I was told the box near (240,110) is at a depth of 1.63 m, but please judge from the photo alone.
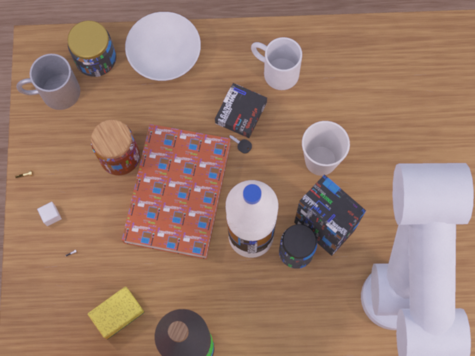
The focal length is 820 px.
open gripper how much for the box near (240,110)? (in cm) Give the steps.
Distance from the camera ≈ 164.7 cm
Opposite edges: (223, 101), (258, 119)
Size in the image = sqrt((258 - 223)^2 + (119 - 101)^2) = 39 px
True size = distance from the camera * size in the image / focal length = 164.7 * 39 / 820 = 7.8 cm
